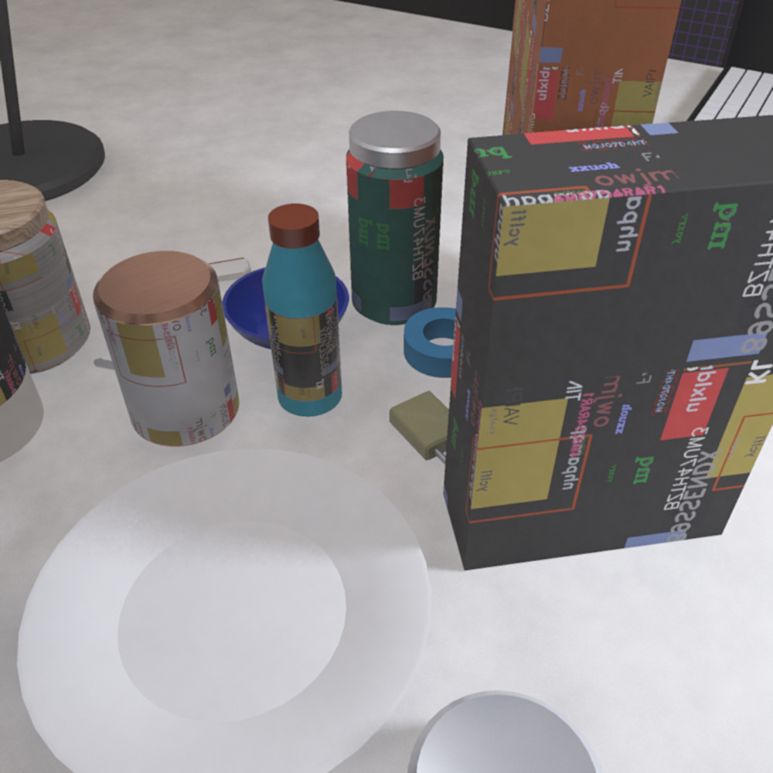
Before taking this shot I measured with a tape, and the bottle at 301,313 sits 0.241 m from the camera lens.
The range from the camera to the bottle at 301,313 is 0.241 m.
